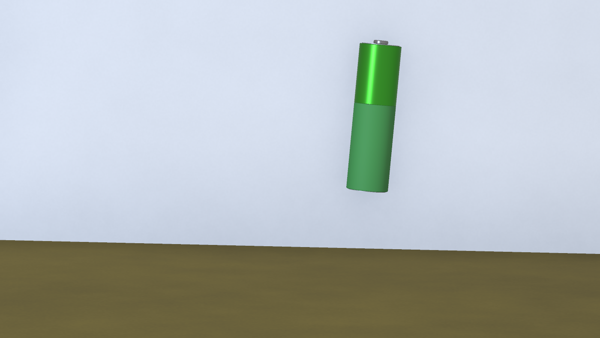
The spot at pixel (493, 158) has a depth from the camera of 606 mm.
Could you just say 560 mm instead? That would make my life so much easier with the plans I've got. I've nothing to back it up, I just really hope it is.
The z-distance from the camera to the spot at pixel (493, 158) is 606 mm.
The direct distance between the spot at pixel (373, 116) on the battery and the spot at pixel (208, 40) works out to 64 mm.
